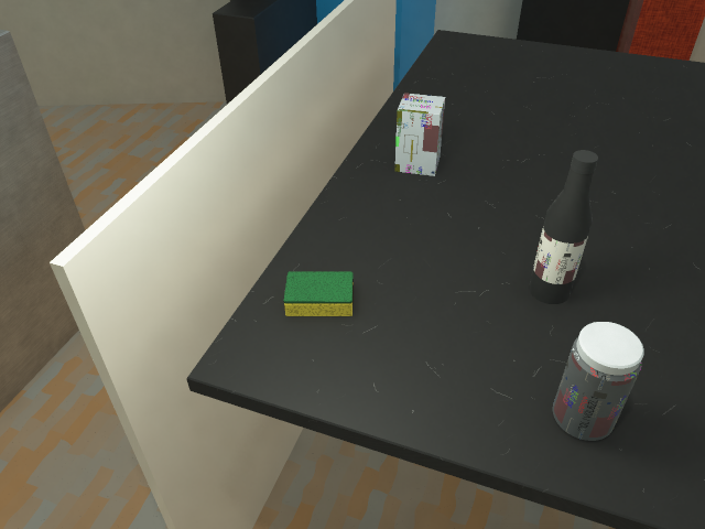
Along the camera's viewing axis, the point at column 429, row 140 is 43.8 inches out.
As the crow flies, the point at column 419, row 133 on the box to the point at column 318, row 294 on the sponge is 15.7 inches.
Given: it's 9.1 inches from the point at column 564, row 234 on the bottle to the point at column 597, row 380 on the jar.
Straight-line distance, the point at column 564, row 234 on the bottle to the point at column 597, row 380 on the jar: 9.1 inches.
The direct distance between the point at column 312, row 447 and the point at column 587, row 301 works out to 42 inches.
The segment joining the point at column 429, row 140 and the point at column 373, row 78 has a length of 25.3 inches.
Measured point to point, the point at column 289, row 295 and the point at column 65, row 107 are 117.9 inches apart.
